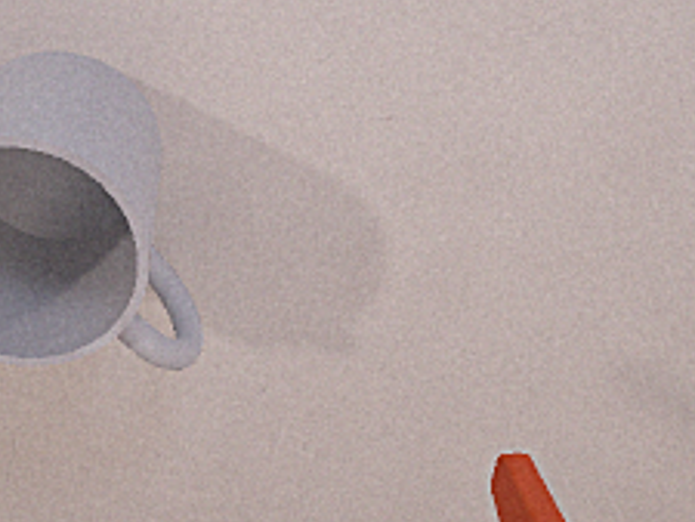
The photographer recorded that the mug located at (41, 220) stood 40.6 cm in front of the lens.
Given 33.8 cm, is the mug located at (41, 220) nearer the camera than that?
No
